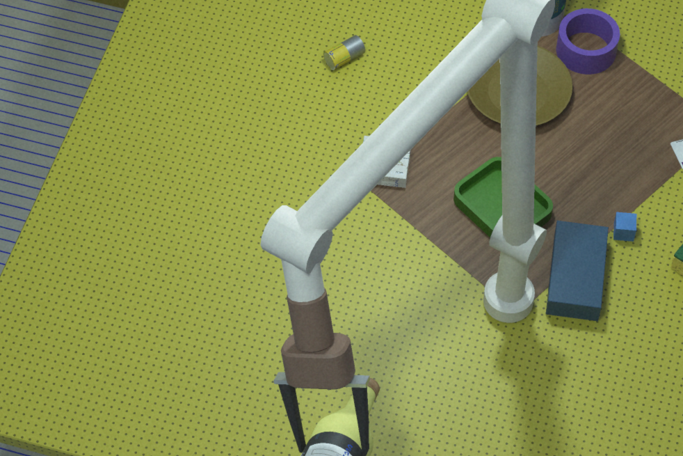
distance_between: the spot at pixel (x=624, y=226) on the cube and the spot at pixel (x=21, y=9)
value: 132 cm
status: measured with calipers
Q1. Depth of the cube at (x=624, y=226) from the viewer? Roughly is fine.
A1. 215 cm

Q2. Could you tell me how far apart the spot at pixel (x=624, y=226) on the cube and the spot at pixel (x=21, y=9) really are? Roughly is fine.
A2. 132 cm

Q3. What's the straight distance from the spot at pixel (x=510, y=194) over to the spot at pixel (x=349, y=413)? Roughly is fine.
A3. 30 cm

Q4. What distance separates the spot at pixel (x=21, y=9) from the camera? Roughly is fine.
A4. 306 cm

